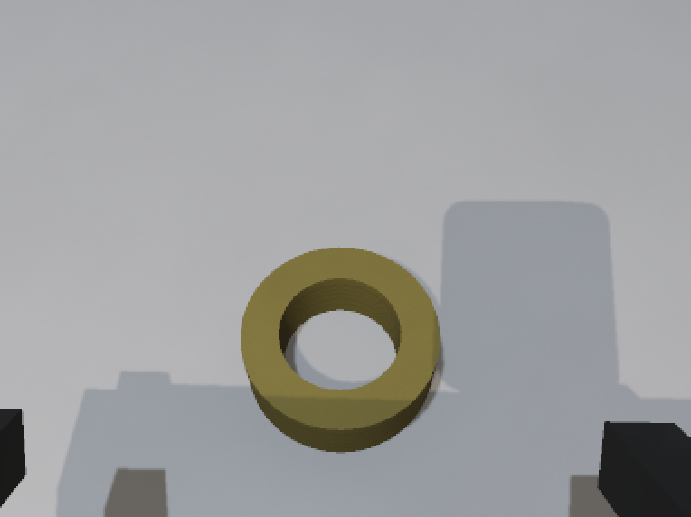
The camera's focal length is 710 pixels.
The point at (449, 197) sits 232 mm from the camera.
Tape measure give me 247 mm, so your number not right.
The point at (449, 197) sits 247 mm from the camera.
